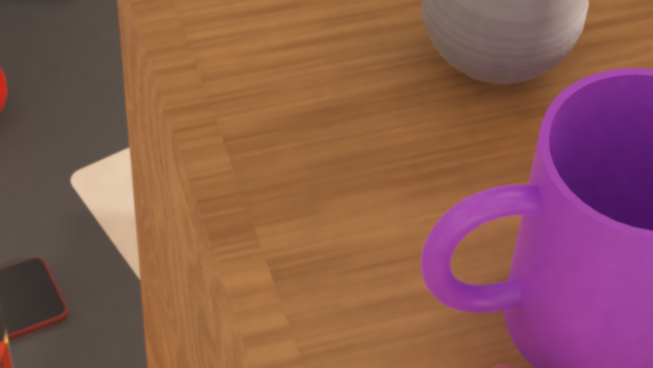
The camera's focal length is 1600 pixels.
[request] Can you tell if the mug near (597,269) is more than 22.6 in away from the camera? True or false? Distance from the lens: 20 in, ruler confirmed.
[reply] false
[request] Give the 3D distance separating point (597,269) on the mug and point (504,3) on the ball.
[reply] 5.4 in
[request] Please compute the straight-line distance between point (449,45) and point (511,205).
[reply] 5 in
